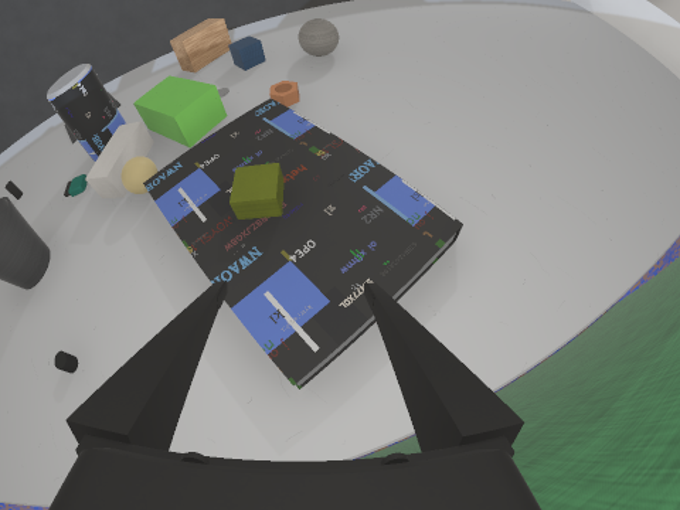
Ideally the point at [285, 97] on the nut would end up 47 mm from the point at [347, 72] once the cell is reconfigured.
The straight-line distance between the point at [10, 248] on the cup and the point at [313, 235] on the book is 299 mm.
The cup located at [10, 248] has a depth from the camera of 201 mm.
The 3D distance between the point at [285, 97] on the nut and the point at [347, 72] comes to 103 mm.
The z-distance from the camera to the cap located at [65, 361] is 194 mm.
